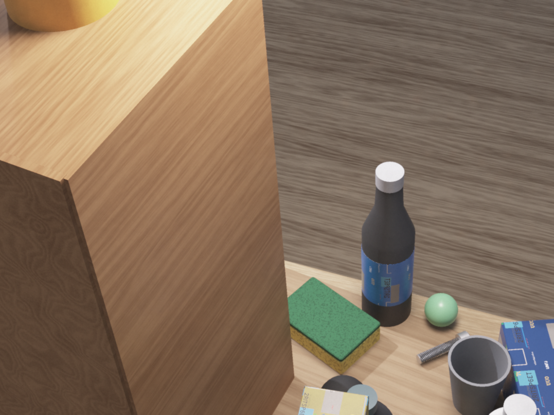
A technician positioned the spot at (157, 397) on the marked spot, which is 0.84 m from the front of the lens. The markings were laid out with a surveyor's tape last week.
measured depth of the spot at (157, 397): 0.84 m.
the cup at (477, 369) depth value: 1.125 m.
